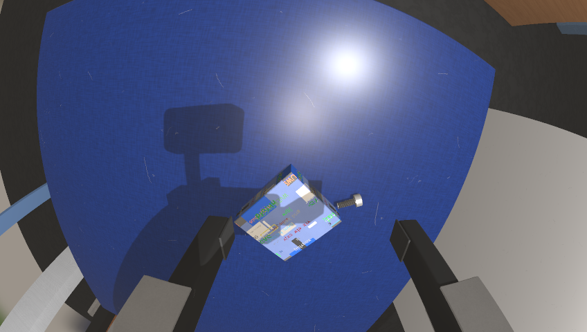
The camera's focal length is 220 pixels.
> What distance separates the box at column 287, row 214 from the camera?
23.4 centimeters
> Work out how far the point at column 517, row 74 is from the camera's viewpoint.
85.8 centimeters
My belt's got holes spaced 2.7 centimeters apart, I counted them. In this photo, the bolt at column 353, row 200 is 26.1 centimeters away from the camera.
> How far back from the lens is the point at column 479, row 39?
84.9 centimeters
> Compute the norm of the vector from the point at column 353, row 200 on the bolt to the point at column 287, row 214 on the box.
8.4 centimeters
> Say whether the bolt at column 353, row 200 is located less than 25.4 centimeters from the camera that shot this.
No
